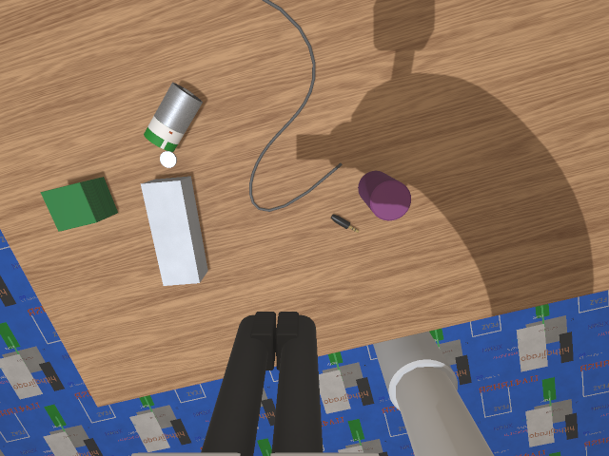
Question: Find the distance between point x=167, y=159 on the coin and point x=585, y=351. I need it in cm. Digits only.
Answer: 159.2

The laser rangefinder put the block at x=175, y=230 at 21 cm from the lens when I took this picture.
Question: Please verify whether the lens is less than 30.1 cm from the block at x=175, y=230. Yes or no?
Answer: Yes.

